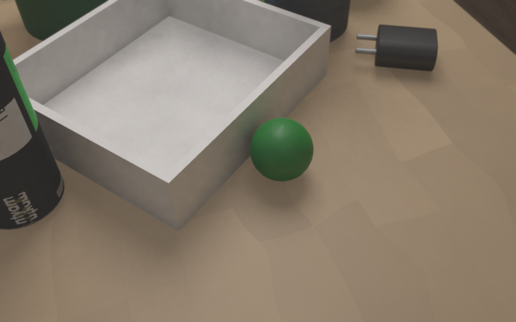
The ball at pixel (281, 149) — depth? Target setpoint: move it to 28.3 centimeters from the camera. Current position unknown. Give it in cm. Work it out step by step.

Physical size ~ 3.8 cm
Edges: (250, 149), (313, 149)
Size in pixels = 313 - 250 = 63 px
Focal length ~ 540 px
Depth = focal length * physical size / size in pixels = 540 * 3.8 / 63 = 32.6 cm
